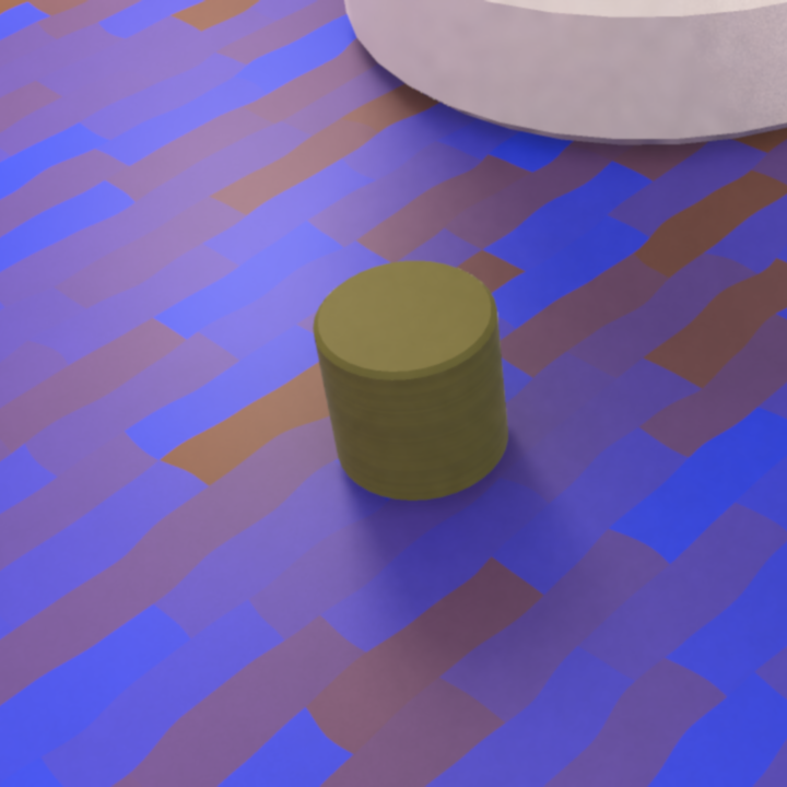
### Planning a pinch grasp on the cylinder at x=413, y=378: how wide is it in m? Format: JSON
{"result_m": 0.027}

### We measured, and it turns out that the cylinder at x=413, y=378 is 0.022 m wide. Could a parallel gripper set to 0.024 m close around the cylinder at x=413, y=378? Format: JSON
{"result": true}

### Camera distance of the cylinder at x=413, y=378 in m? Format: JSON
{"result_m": 0.182}

